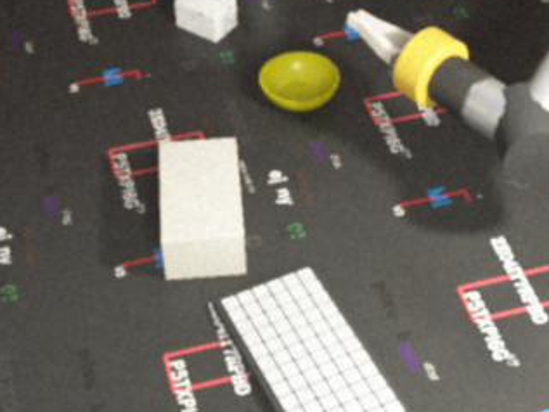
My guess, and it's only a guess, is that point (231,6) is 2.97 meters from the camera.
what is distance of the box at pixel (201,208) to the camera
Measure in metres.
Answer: 1.41
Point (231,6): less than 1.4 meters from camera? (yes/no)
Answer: No
